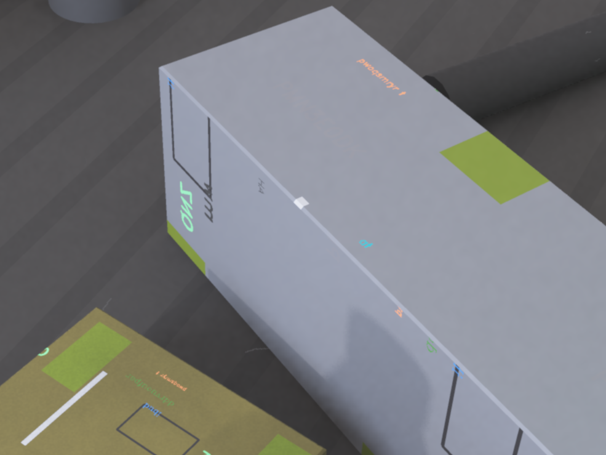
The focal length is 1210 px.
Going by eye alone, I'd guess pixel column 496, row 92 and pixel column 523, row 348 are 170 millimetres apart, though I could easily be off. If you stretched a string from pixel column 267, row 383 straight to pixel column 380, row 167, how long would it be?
about 86 millimetres
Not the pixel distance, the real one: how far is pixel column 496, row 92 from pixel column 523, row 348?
about 199 millimetres
